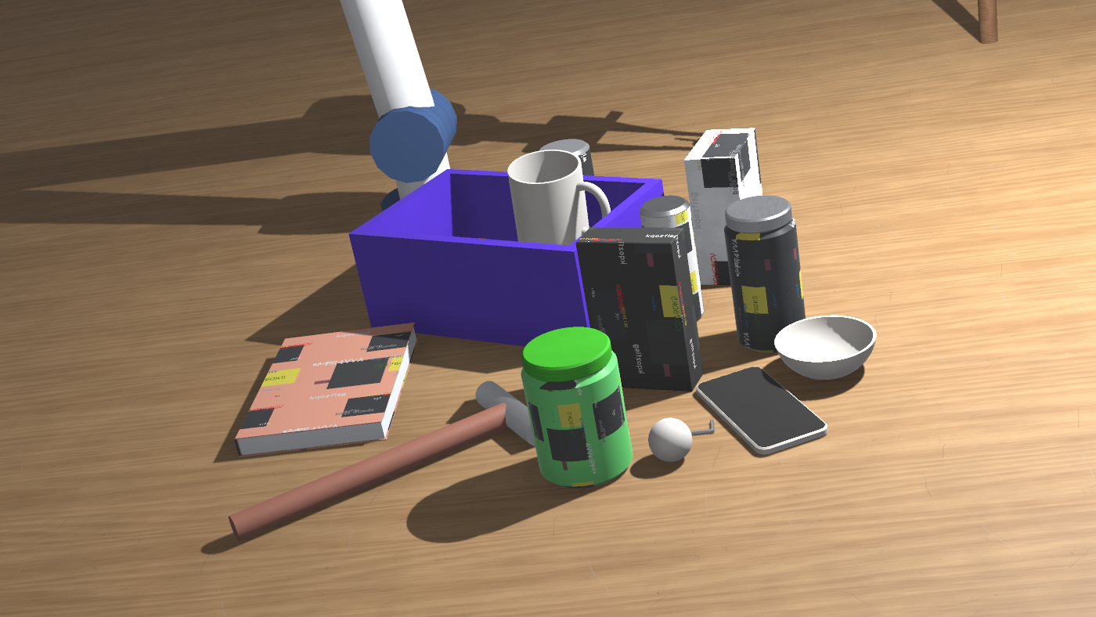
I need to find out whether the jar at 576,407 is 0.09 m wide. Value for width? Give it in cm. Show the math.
Distance ≈ 128.8 cm
Opposite edges: (529, 417), (623, 398)
Span in the image = √((623 − 529)² + (417 − 398)²) = 96 px
Focal length ≈ 1450 px
True span = distance × span in the image / focal length = 128.8 × 96 / 1450 = 8.5 cm
